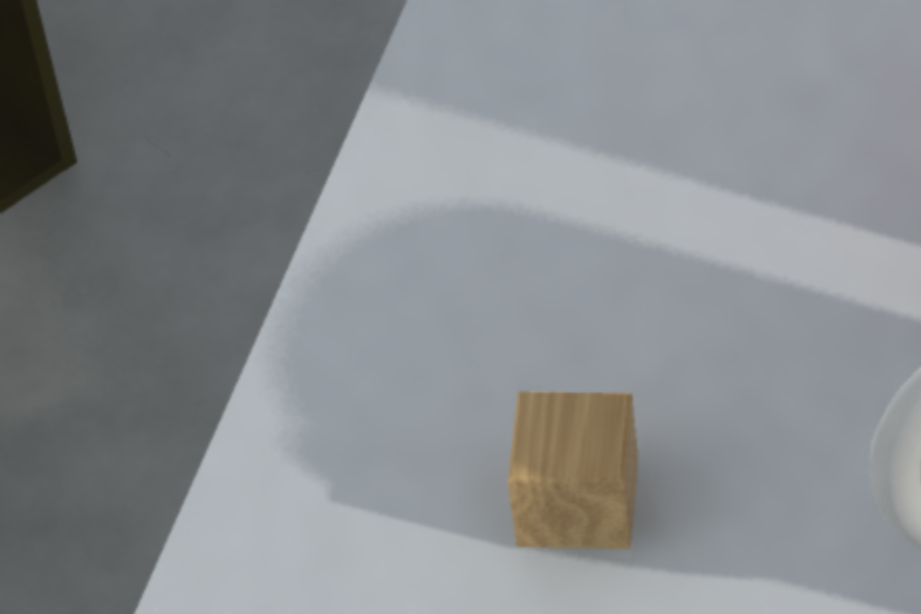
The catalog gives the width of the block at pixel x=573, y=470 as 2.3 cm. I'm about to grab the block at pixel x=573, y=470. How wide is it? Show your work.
True size = 2.3 cm, as given
There's nothing to calculate: the width is 2.3 cm.
